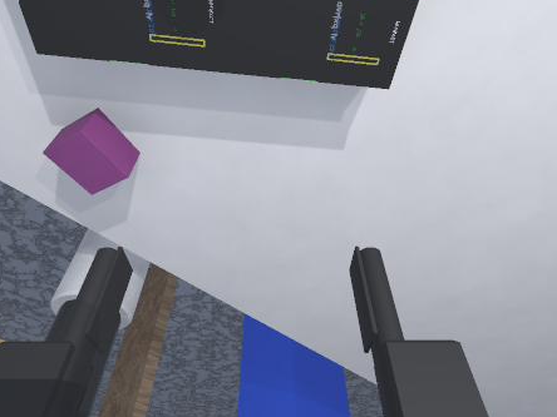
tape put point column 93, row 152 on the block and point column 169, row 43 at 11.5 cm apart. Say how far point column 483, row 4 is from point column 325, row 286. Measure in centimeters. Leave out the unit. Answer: 35.5
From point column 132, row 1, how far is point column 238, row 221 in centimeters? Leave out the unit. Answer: 23.4
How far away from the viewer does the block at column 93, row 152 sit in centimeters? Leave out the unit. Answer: 29.2
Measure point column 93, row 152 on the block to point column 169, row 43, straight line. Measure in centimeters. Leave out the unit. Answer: 11.5
